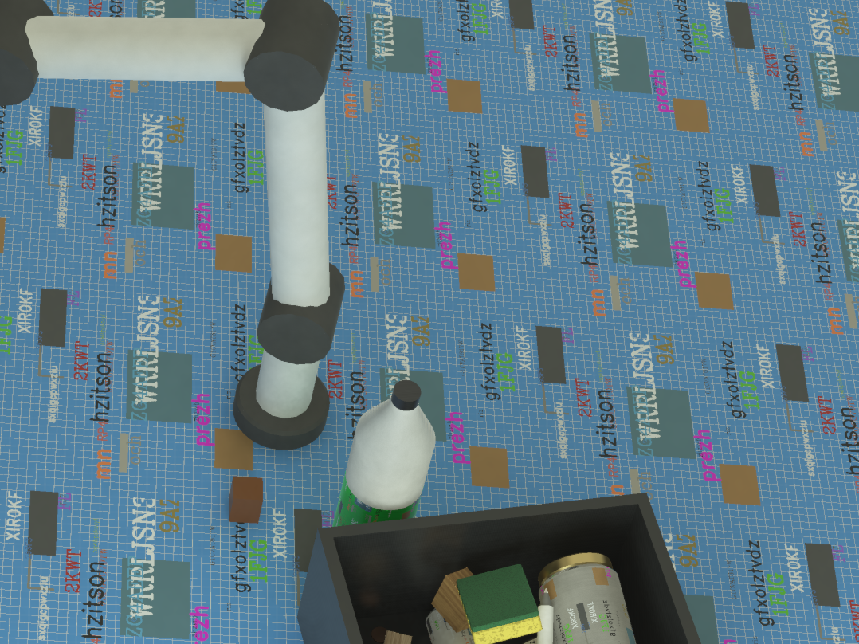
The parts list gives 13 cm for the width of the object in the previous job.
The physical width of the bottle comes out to 9 cm.
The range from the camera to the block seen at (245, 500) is 353 cm.
